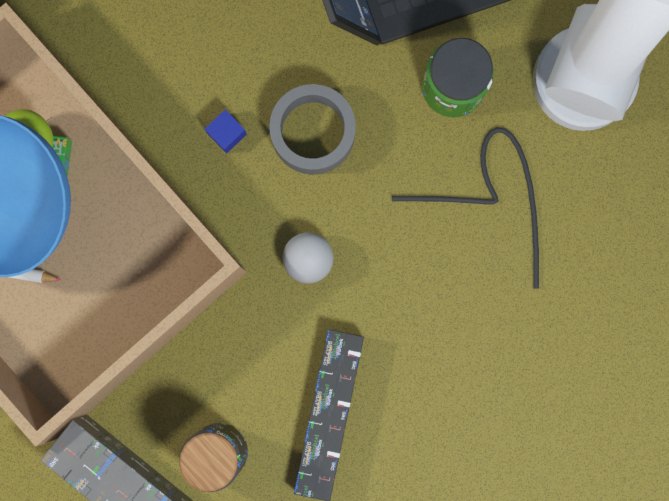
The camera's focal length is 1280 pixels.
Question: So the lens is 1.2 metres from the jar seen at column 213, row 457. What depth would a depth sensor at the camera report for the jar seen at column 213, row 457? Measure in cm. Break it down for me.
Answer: Depth ~ 120.0 cm, as given
Answer: 120.0 cm
